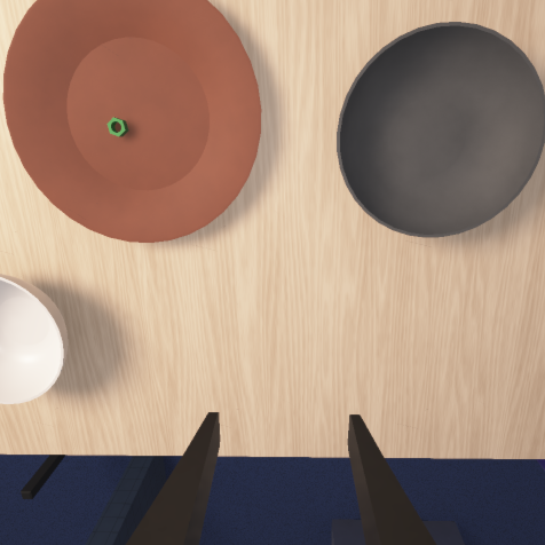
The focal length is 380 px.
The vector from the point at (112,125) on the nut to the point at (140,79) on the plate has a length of 52 millimeters.
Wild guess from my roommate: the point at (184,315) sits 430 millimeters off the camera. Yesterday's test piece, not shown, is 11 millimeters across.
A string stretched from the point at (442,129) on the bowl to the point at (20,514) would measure 2378 millimeters.
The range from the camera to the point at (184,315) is 448 millimeters.
